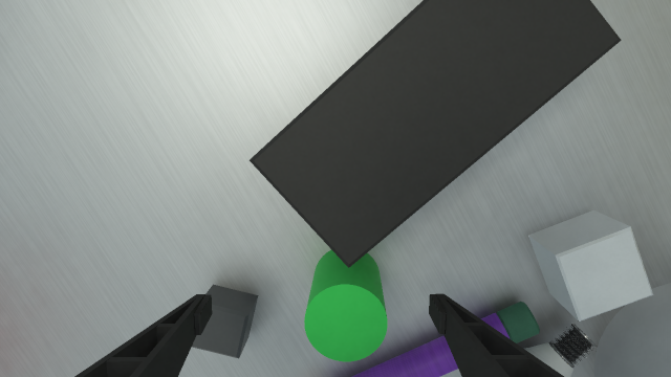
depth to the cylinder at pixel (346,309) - 0.17 m
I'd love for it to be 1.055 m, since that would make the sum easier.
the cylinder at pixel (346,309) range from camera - 0.17 m
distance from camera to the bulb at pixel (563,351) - 0.201 m
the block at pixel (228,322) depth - 0.199 m
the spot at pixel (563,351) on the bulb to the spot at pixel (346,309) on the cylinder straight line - 0.102 m
